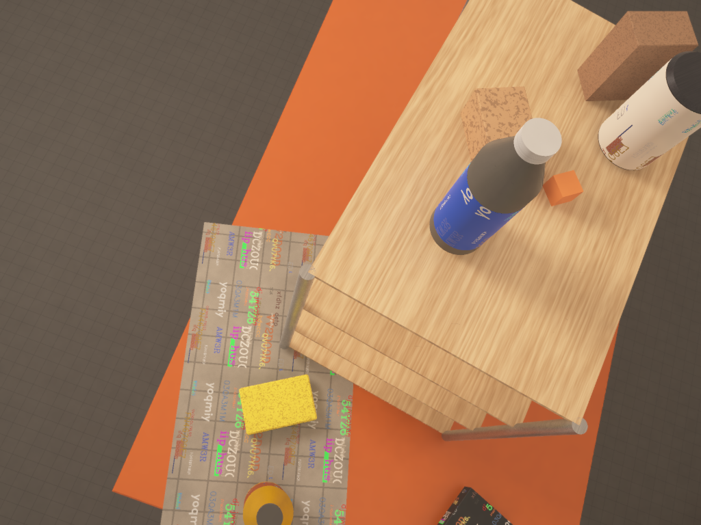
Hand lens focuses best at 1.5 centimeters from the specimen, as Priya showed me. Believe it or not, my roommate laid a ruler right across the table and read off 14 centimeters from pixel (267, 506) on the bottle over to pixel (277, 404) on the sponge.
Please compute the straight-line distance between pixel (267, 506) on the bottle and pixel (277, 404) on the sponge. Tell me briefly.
That's given as 14 centimeters.
